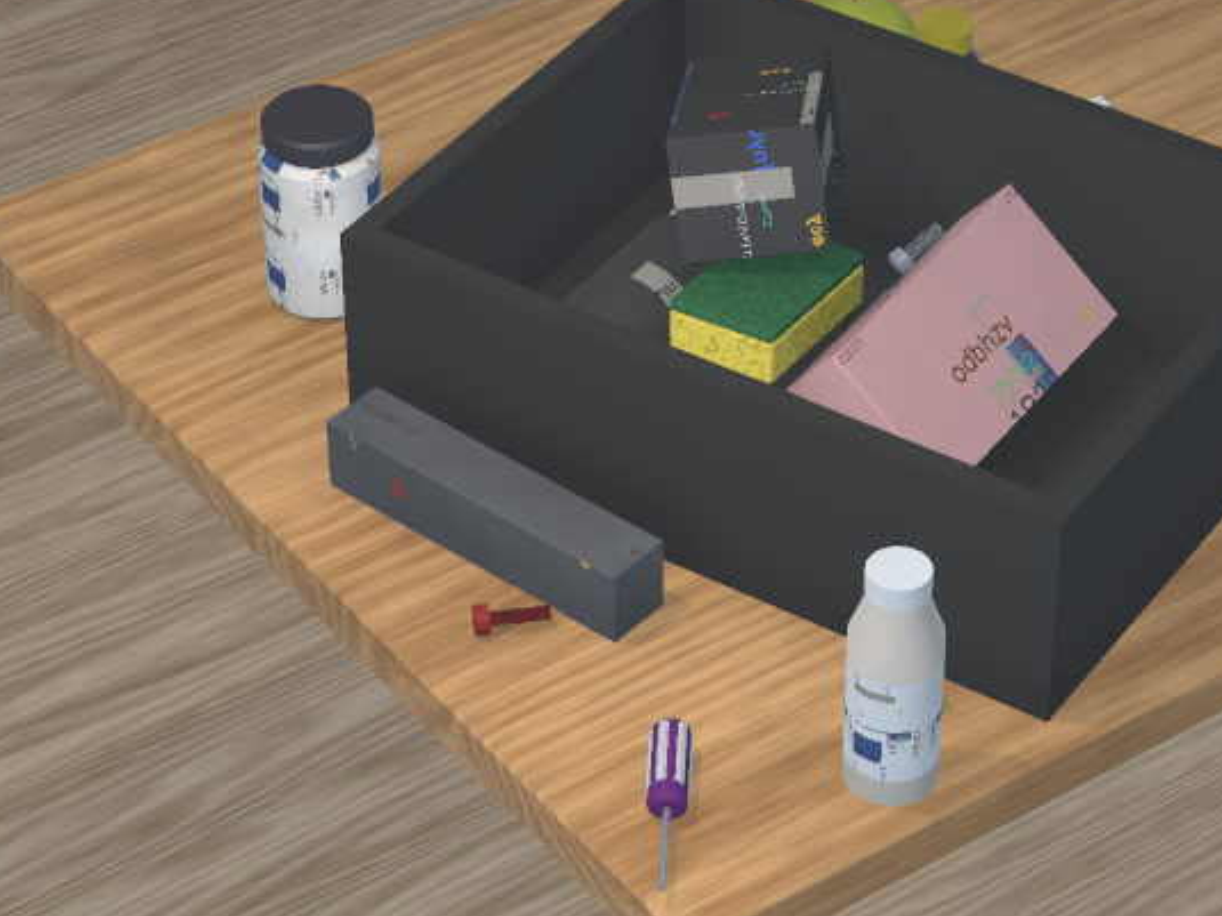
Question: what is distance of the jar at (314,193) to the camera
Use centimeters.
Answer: roughly 218 cm

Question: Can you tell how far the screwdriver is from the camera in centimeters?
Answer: roughly 194 cm

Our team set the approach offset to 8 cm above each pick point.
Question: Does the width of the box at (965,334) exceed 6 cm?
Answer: yes

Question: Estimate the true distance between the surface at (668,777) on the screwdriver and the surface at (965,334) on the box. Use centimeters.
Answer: roughly 30 cm

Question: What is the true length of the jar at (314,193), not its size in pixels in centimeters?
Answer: roughly 12 cm

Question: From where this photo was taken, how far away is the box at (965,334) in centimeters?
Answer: roughly 212 cm

